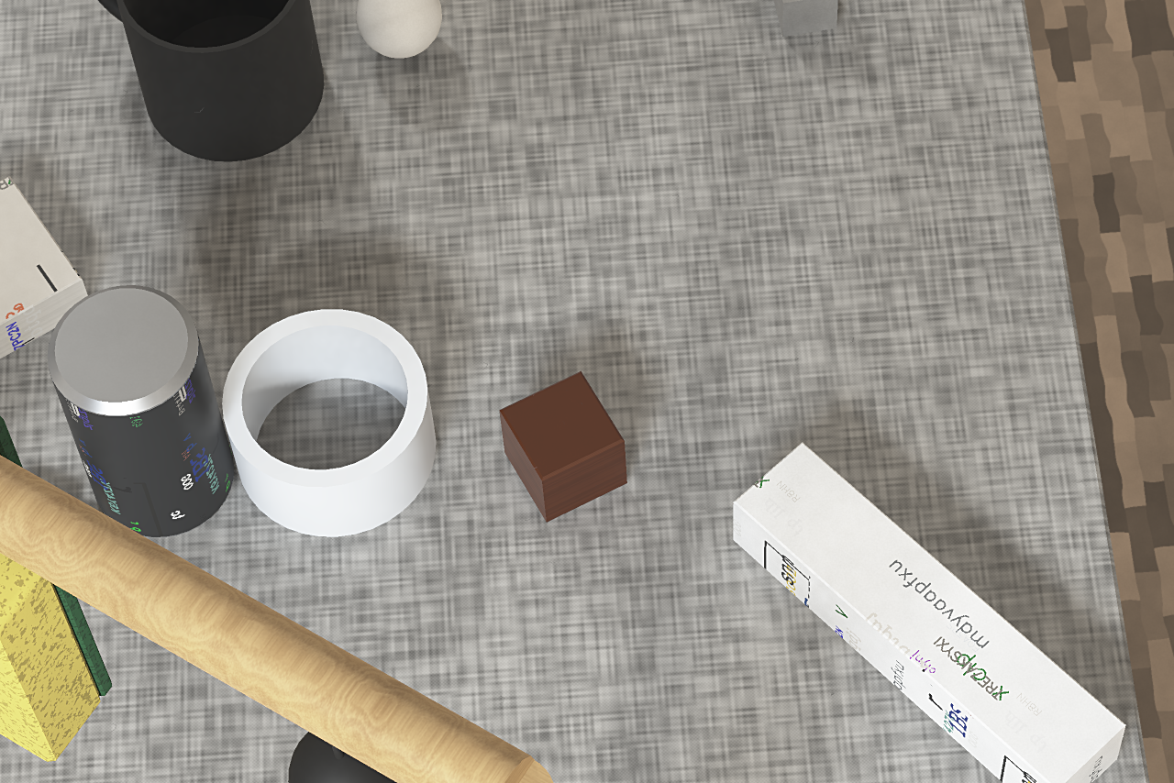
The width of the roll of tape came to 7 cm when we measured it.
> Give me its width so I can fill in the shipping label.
7 cm
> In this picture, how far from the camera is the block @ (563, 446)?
110 cm
